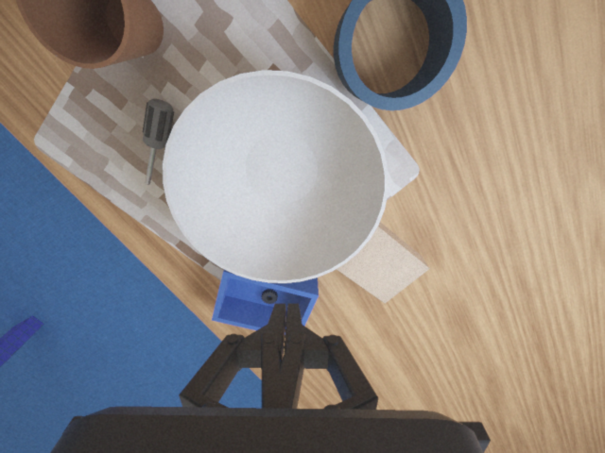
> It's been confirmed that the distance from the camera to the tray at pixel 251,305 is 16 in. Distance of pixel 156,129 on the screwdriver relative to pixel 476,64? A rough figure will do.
12 in
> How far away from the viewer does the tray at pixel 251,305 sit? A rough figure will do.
16 in
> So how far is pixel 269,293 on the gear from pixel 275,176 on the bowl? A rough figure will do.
6 in
